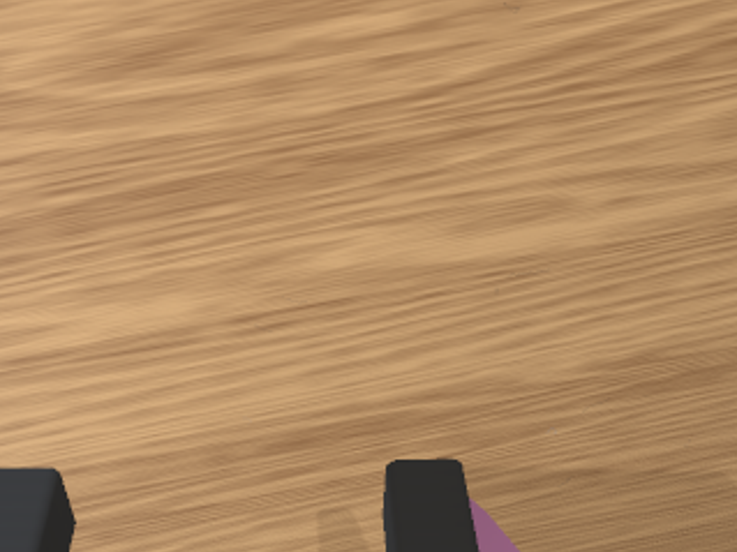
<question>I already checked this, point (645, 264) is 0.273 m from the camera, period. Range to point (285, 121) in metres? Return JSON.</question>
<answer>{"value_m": 0.212}</answer>
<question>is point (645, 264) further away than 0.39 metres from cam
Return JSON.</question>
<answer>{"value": false}</answer>
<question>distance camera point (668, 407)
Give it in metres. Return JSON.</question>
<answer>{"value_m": 0.325}</answer>
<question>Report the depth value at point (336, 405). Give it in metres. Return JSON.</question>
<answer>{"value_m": 0.284}</answer>
